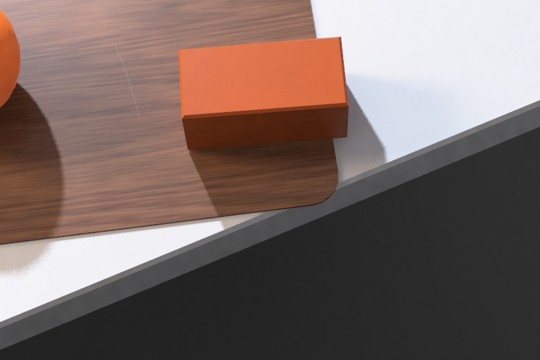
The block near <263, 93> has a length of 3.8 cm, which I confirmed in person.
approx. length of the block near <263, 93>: 3.8 cm
